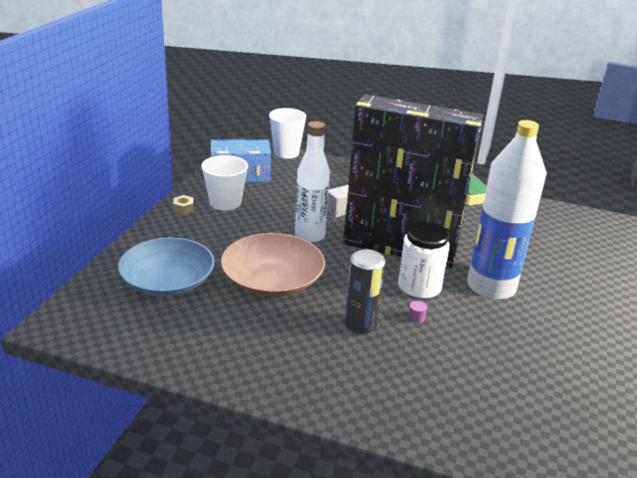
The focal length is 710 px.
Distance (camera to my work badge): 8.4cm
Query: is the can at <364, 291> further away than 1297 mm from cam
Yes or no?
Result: no
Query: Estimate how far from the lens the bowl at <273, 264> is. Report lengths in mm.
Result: around 1288 mm
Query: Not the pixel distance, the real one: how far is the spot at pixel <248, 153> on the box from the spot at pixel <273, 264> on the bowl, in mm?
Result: around 337 mm
